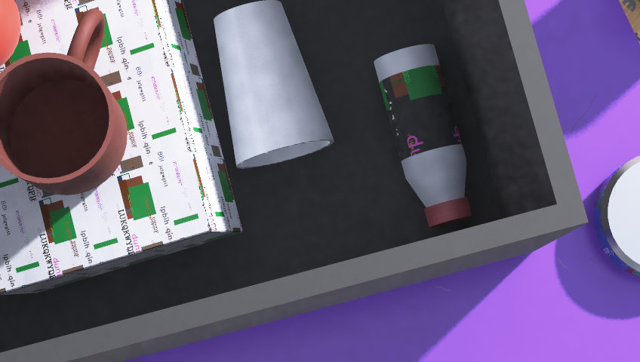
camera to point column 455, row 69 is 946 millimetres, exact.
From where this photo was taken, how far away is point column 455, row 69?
946 millimetres
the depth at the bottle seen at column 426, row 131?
903 millimetres
